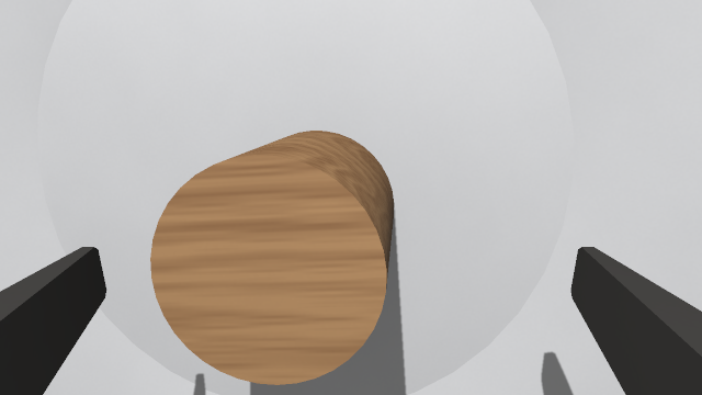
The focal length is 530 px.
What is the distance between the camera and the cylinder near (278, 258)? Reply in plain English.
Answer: It's 3.7 inches away.
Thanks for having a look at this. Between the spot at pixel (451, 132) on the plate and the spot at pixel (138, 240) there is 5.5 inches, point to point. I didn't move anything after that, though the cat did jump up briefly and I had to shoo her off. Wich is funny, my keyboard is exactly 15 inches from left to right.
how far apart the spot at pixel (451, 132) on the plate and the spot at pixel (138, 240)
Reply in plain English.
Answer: Using the given value, 5.5 inches.
